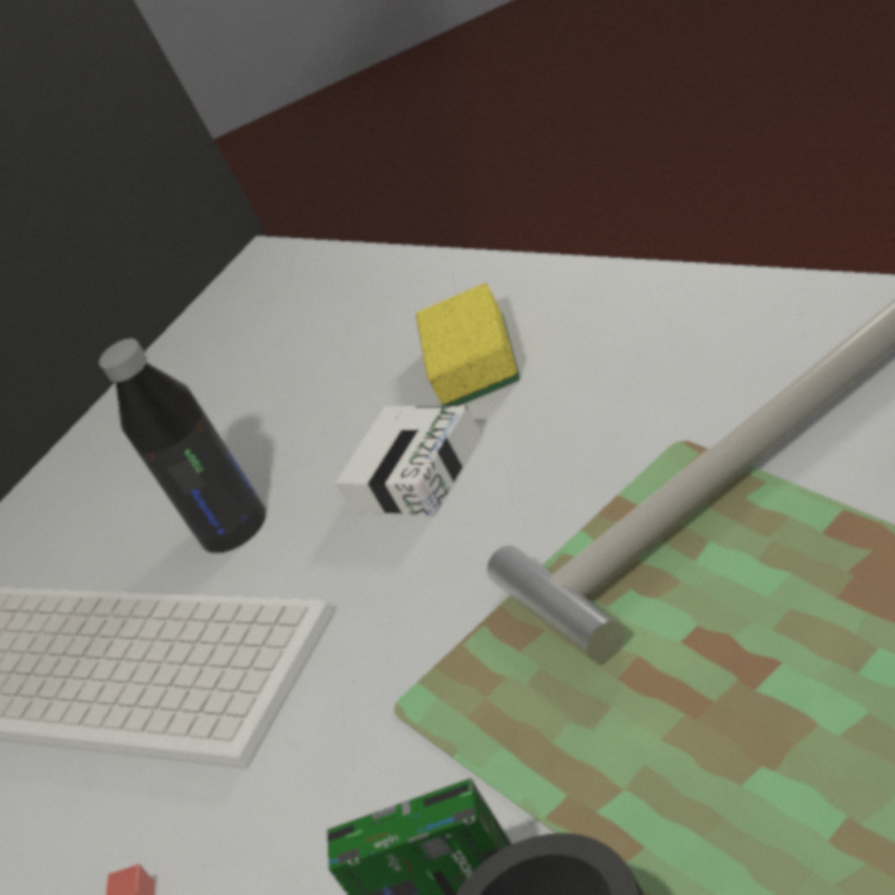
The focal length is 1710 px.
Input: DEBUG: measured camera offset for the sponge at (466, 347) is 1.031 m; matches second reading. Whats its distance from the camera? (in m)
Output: 1.031 m
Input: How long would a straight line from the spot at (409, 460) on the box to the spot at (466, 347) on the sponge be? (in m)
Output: roughly 0.094 m
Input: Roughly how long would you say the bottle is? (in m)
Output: roughly 0.146 m
